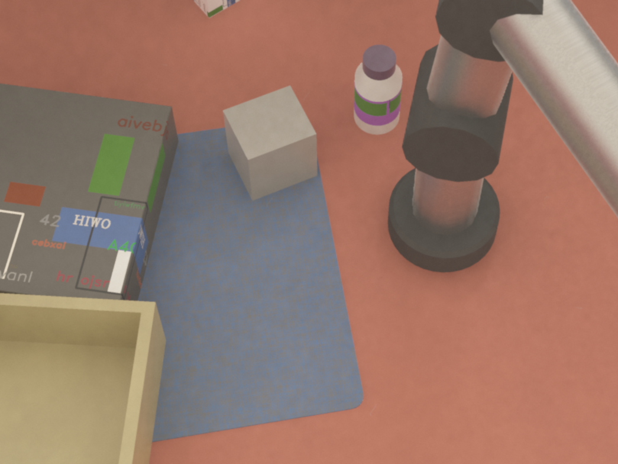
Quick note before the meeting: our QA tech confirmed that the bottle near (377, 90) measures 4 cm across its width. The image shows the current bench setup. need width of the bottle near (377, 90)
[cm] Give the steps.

Physical size = 4.0 cm (as stated)
There's nothing to calculate: the width is 4.0 cm.
